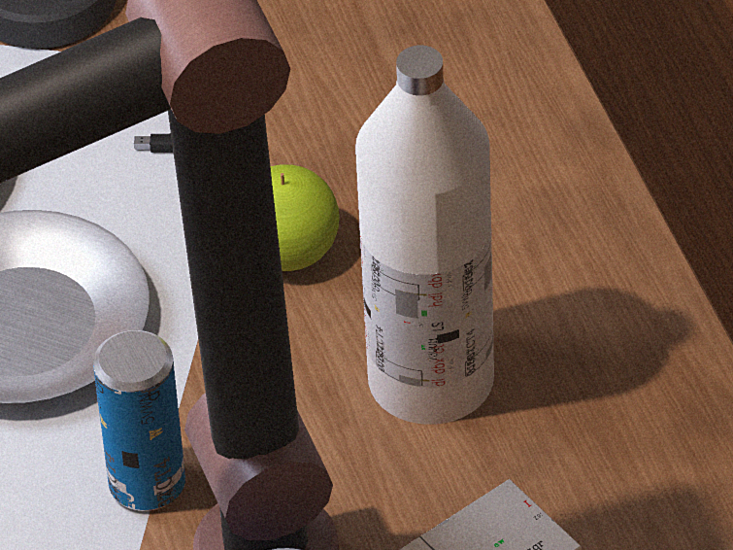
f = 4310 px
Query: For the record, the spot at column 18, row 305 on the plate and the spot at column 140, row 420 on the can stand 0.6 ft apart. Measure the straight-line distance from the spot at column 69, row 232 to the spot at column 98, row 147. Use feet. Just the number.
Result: 0.3
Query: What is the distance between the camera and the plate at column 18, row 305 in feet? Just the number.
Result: 7.8
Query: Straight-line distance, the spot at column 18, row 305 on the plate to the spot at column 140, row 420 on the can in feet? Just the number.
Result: 0.6
